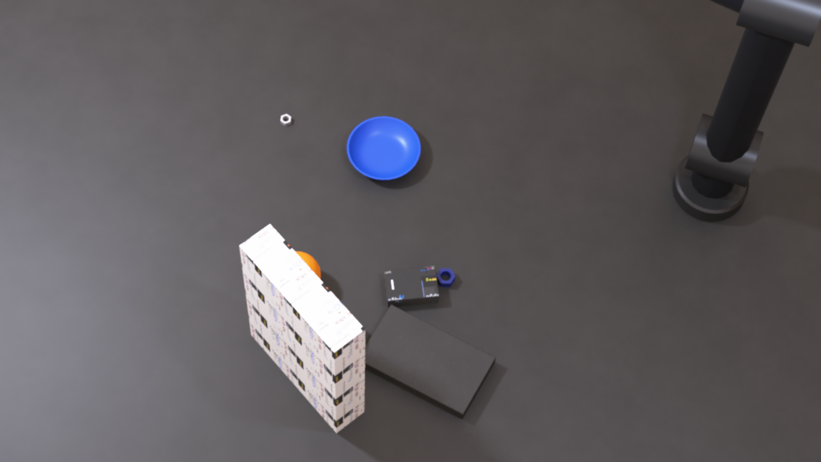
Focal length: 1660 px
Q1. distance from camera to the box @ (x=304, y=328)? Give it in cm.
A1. 223

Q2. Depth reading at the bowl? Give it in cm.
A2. 267

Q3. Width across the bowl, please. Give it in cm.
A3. 12

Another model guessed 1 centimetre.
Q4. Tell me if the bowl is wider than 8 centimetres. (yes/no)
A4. yes

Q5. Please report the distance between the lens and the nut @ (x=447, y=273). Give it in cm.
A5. 256

